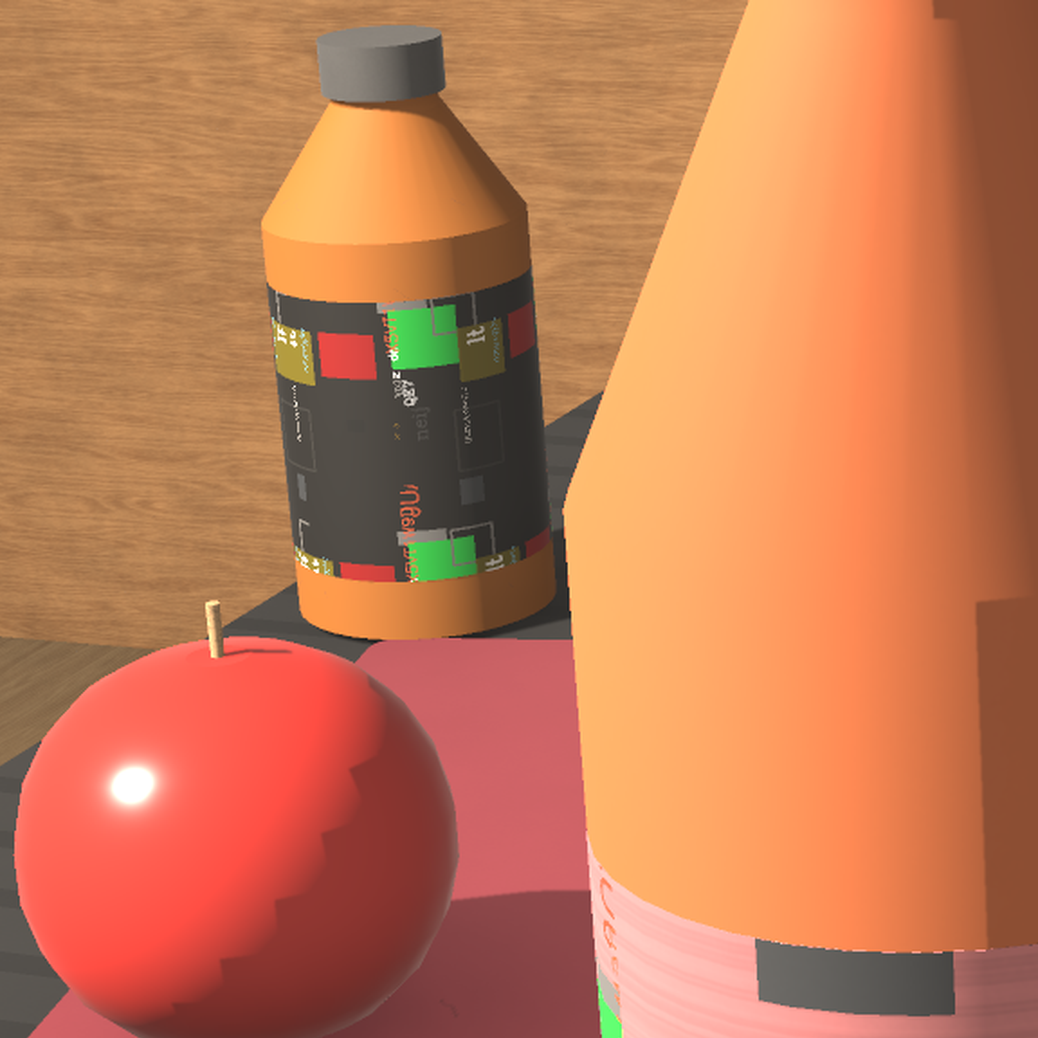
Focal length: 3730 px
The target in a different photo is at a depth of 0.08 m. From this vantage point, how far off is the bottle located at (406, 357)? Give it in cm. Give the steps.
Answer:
Actual span ≈ 6.4 cm
Edges: (273, 342), (535, 321)
Apparent span = √((535 - 273)² + (342 - 321)²) = 263 px
Distance from the camera = focal length × actual span / apparent span = 3730 × 6.4 / 263 = 90.8 cm
